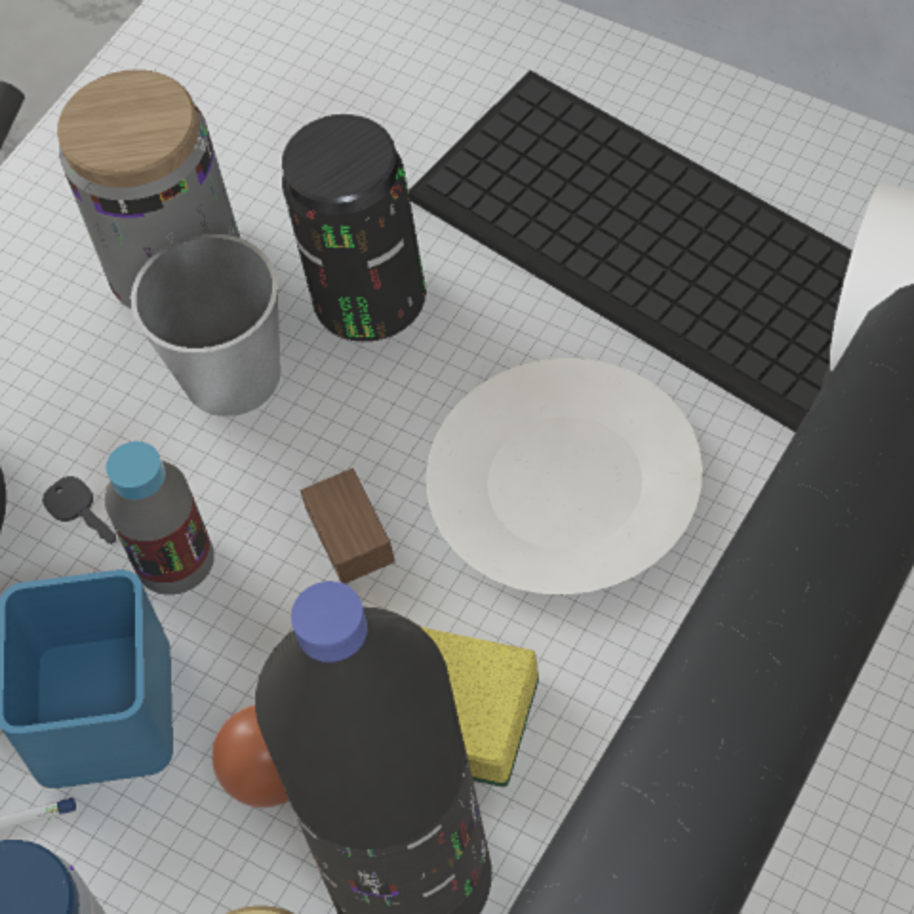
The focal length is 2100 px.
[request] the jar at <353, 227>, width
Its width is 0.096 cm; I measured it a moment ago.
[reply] Roughly 7 cm. The 0.096 cm figure must have the wrong number or unit.
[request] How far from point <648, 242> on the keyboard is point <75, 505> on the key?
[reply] 39 cm
